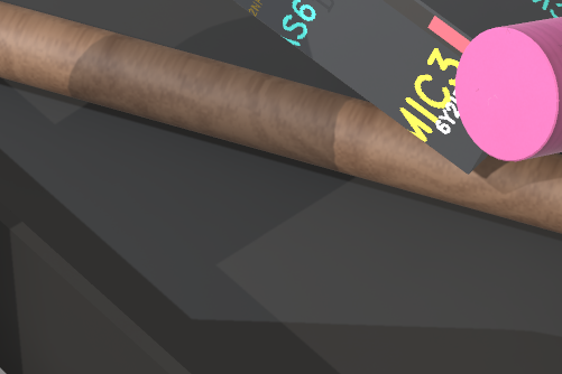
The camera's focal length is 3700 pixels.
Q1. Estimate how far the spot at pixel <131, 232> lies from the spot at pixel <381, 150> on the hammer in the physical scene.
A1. approx 0.085m

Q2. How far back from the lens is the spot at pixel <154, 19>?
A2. 1.264m from the camera.

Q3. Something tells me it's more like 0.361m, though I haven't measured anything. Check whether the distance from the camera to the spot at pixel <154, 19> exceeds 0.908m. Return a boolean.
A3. true

